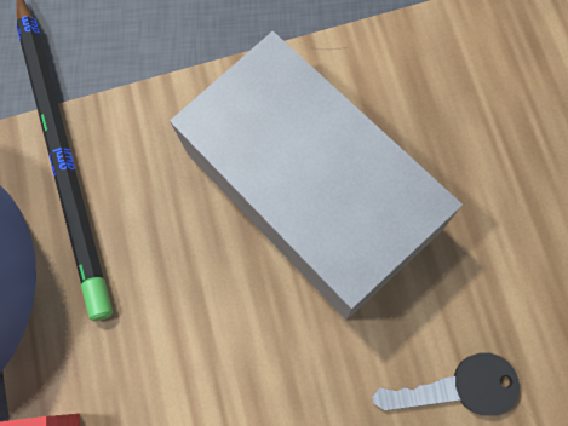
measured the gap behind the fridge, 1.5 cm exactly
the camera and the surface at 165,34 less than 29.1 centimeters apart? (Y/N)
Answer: Y.
